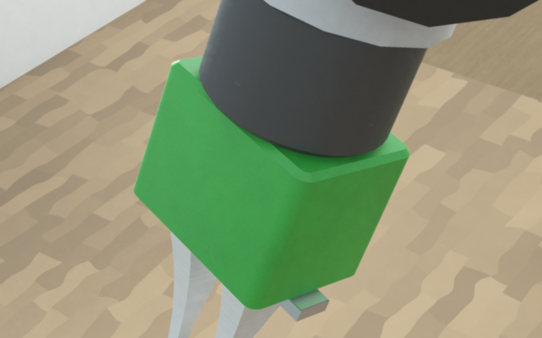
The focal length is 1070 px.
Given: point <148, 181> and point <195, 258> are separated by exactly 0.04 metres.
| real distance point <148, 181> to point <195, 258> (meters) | 0.04 |
